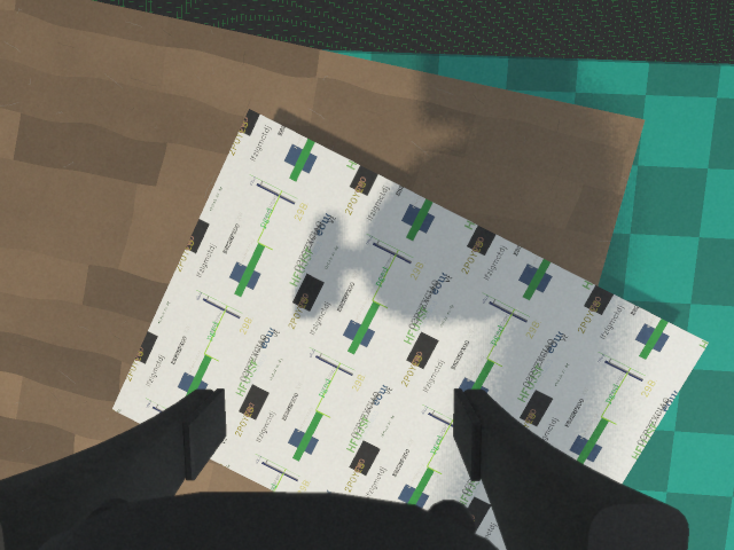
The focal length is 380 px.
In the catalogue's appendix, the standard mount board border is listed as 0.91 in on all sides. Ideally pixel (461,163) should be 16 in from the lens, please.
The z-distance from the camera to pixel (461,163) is 8 in.
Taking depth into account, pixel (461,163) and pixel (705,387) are 7 in apart.
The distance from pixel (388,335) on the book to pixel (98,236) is 6 in.
